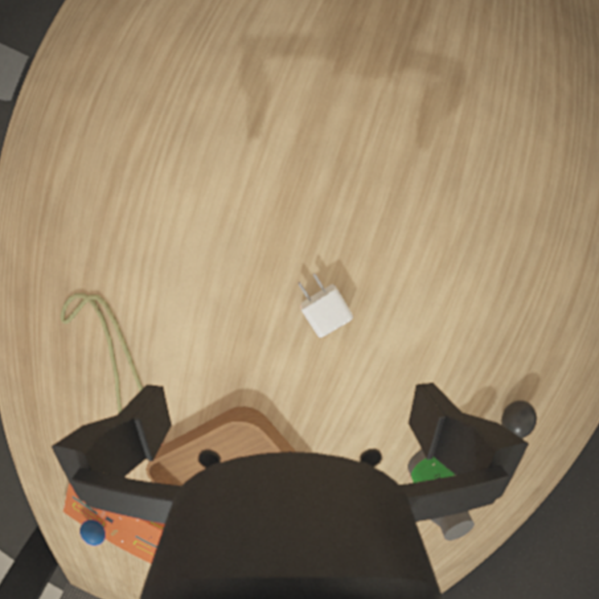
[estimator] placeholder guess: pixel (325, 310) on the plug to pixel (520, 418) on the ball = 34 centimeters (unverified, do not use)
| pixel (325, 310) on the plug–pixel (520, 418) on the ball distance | 23 centimeters. |
